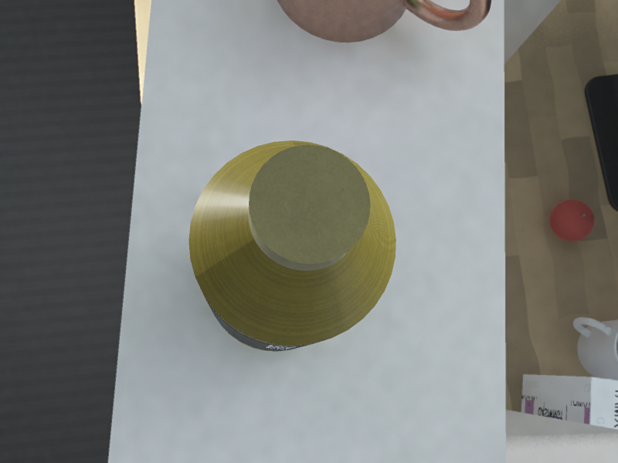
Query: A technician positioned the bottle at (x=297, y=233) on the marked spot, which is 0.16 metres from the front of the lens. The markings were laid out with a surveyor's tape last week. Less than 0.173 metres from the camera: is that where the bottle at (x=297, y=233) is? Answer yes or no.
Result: yes
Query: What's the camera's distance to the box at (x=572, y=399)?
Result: approx. 0.802 metres
